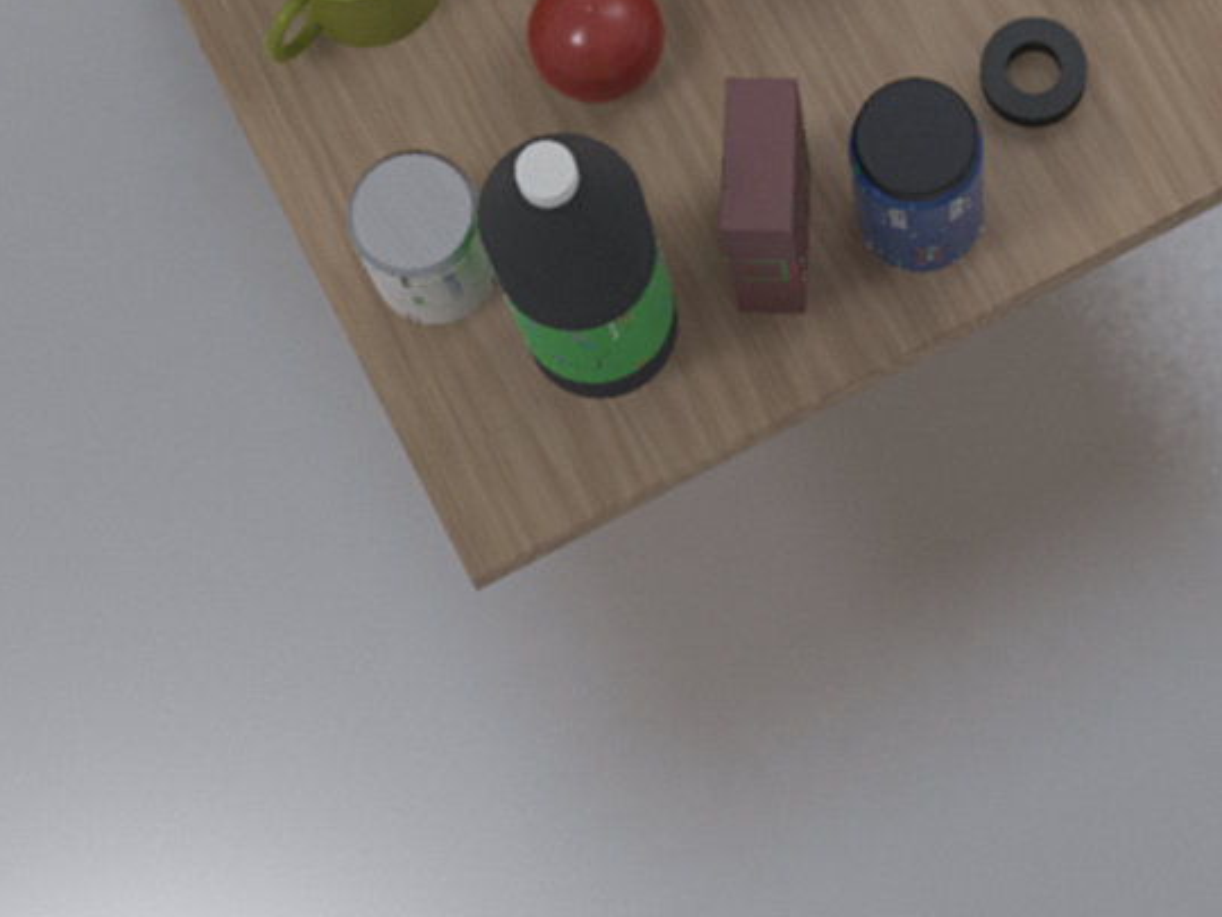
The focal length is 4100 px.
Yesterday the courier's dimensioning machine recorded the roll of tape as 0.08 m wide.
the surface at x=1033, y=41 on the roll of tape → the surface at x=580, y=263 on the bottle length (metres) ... 0.51
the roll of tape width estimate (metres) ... 0.08
